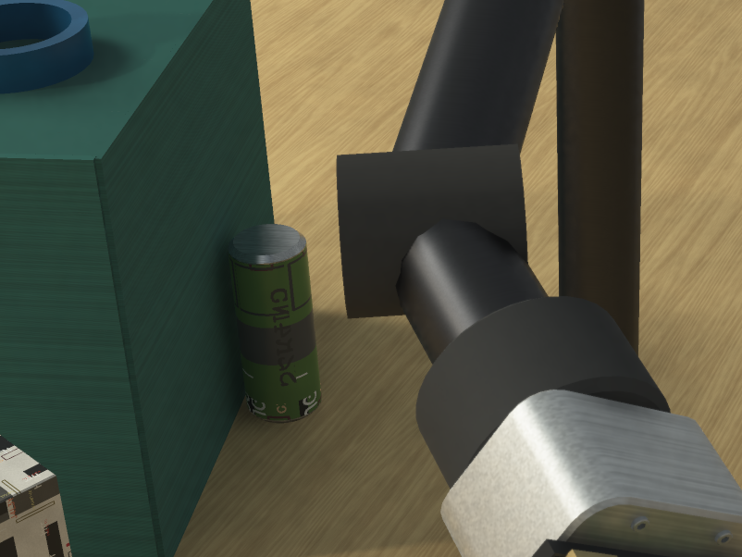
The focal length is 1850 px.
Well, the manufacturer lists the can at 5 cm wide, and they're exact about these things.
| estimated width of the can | 5 cm |
